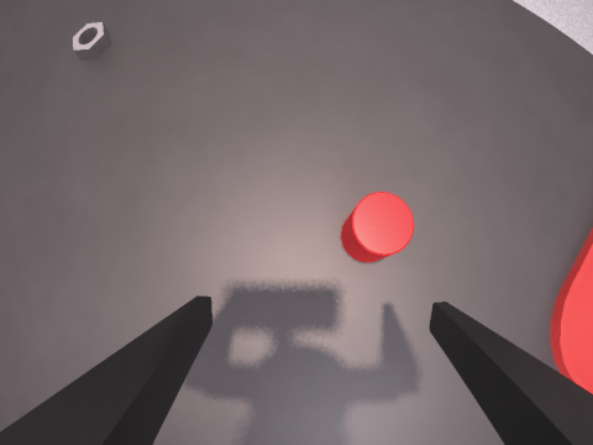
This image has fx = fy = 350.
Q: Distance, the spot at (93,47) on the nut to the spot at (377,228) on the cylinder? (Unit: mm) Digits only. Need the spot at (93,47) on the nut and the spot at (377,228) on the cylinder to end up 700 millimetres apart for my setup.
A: 279
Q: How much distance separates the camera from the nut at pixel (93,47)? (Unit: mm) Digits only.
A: 248
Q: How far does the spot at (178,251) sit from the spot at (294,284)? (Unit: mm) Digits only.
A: 81
